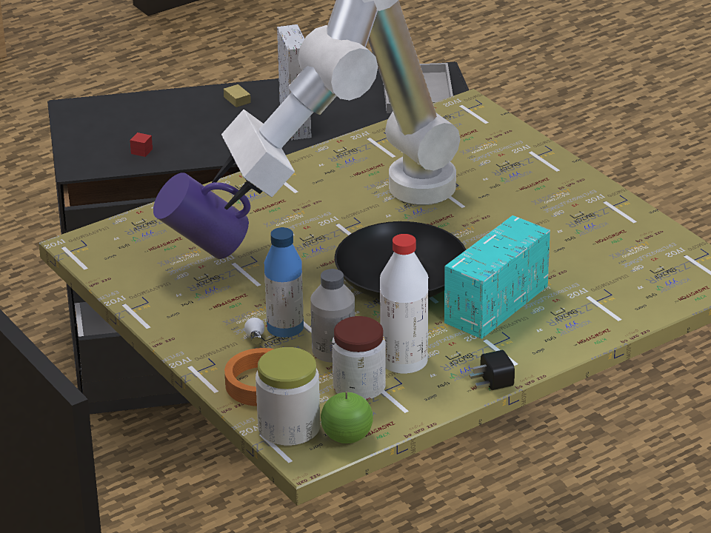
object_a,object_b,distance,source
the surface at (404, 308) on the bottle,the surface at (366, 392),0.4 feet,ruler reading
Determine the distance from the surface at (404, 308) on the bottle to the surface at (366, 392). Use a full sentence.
The direct distance between the surface at (404, 308) on the bottle and the surface at (366, 392) works out to 0.4 feet.

